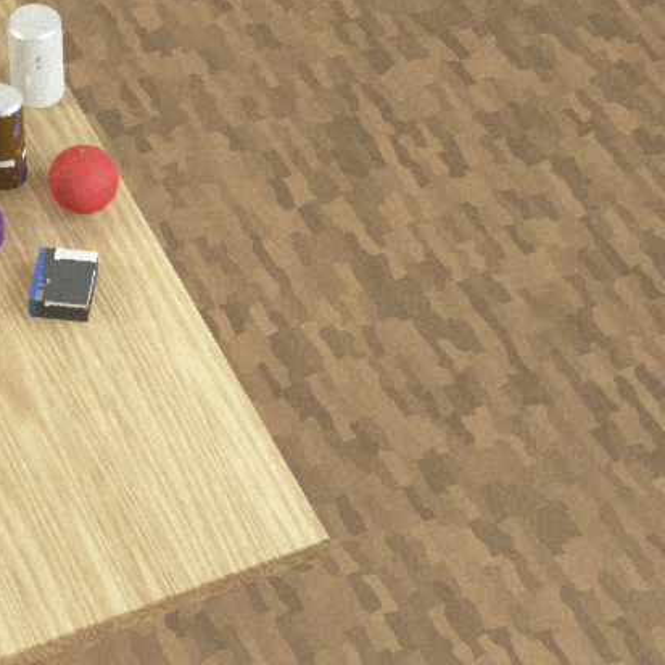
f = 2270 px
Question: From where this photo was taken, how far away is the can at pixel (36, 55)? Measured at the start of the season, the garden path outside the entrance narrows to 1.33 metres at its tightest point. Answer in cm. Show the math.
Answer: Real size ≈ 6.3 cm
Edges: (10, 58), (62, 55)
Size in the image = √((62 - 10)² + (58 - 55)²) = 52 px
Distance = focal length · real size / size in the image = 2270 · 6.3 / 52 = 275.0 cm
